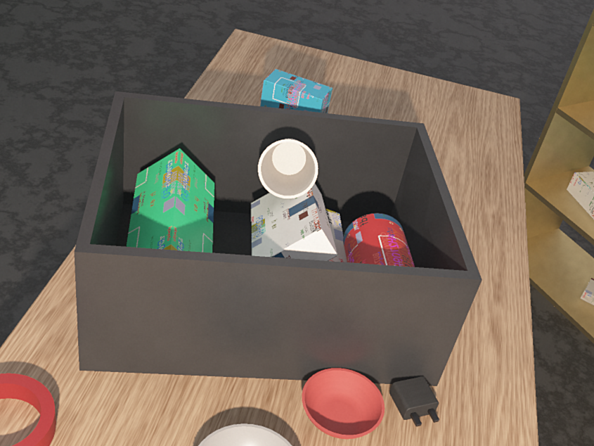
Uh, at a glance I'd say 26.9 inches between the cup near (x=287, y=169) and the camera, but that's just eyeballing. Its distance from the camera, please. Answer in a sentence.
Its depth is about 37 inches.

